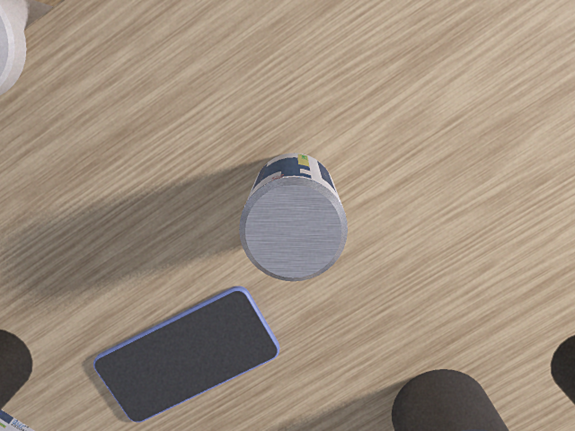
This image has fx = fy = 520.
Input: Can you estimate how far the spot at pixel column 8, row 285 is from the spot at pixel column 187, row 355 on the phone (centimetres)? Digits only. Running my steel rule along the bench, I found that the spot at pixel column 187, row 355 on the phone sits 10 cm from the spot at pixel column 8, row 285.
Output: 10
